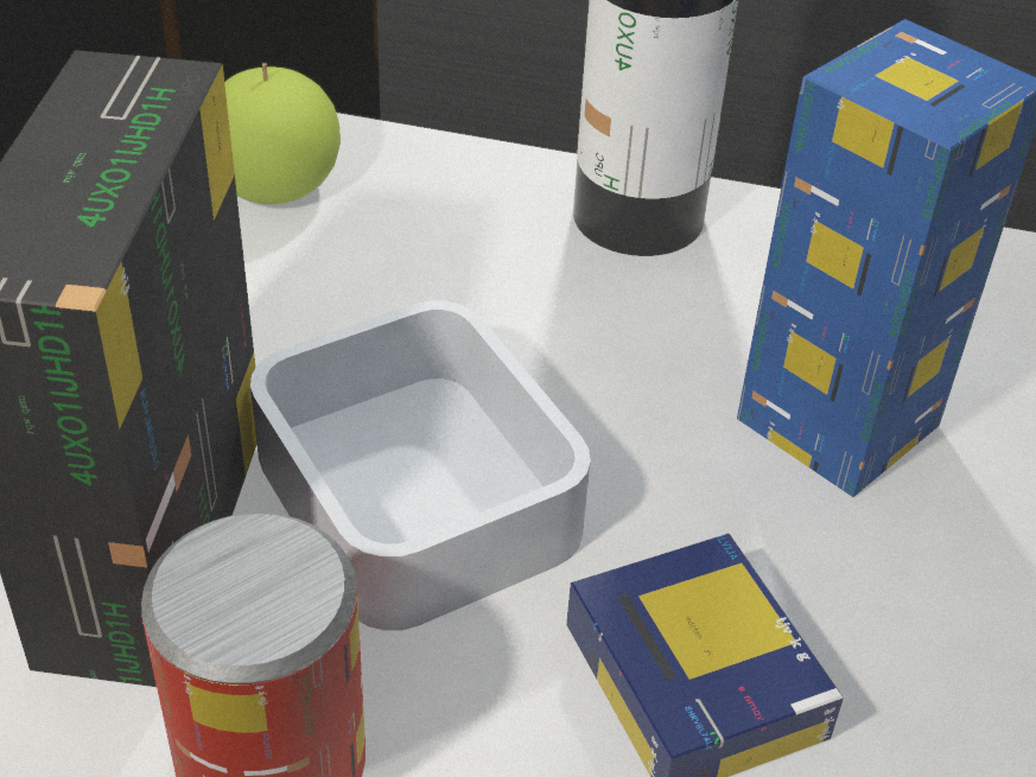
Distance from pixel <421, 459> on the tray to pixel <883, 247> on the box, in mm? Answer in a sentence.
The vector from pixel <883, 247> on the box to pixel <421, 459> on the tray has a length of 235 millimetres.
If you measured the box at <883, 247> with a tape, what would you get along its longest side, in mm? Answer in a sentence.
The longest visible dimension of the box at <883, 247> is 208 millimetres.
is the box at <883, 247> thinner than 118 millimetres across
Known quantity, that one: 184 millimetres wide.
no
